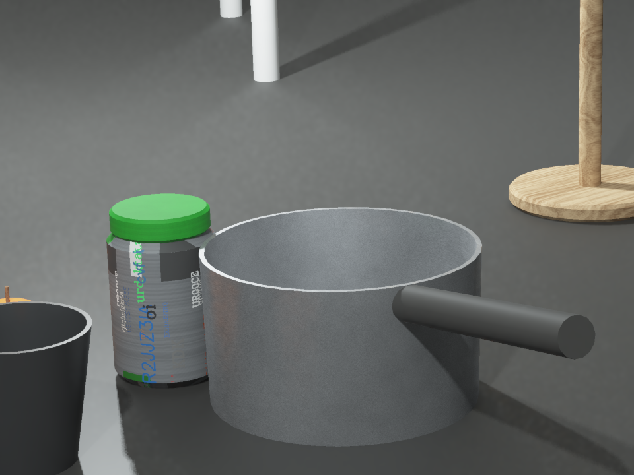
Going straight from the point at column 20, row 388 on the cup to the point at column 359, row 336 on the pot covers 19.3 cm.
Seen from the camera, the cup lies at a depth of 107.6 cm.
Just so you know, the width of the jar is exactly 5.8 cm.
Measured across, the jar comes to 5.8 cm.
